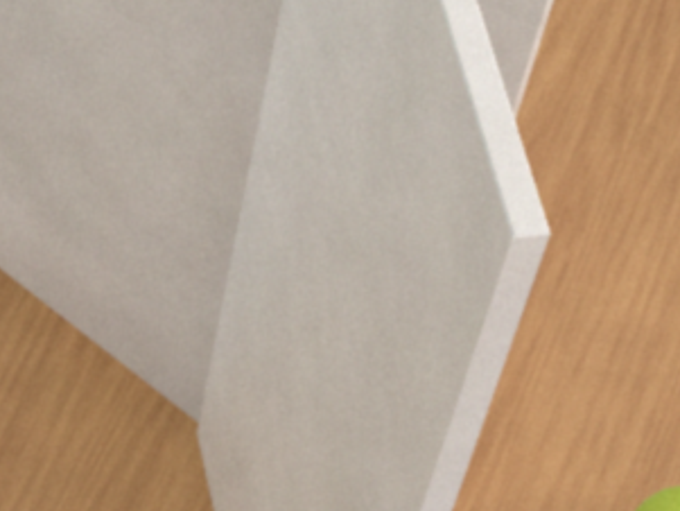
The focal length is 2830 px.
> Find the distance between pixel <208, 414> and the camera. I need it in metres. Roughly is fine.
1.6 m
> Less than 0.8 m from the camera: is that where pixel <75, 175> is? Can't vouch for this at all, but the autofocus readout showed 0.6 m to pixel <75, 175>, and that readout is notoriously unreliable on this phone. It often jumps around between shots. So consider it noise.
no
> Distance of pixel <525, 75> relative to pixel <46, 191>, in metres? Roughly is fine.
0.3 m
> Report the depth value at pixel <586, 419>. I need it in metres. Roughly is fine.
1.7 m
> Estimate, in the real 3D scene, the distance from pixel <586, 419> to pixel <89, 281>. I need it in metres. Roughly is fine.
0.3 m
